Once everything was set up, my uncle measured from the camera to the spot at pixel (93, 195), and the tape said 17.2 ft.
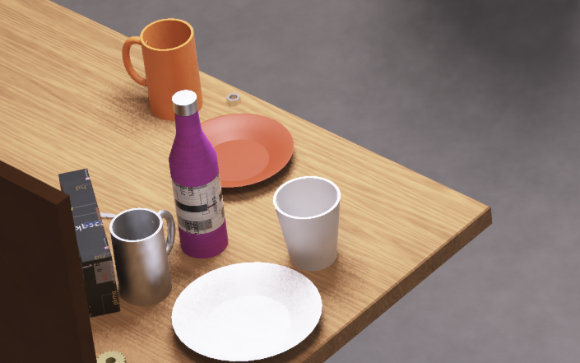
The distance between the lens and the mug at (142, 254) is 16.9 ft.
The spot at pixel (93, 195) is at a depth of 17.2 ft.
